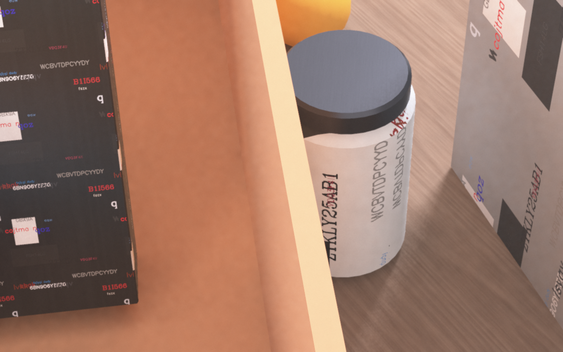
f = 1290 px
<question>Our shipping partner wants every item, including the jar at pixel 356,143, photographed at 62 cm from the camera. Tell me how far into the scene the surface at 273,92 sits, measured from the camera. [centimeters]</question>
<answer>52</answer>
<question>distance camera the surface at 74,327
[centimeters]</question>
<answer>71.1</answer>
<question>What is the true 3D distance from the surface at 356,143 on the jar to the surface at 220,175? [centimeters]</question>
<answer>15.6</answer>
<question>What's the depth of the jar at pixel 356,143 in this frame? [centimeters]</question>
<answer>65.5</answer>
